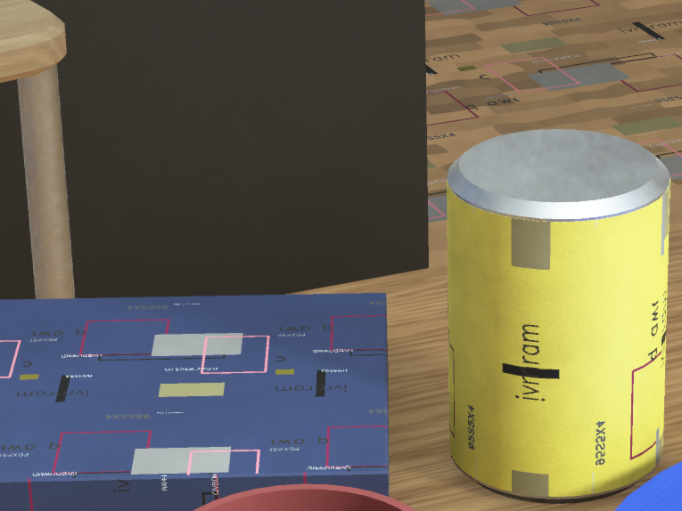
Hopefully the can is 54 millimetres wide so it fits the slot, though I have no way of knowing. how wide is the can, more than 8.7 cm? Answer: No.
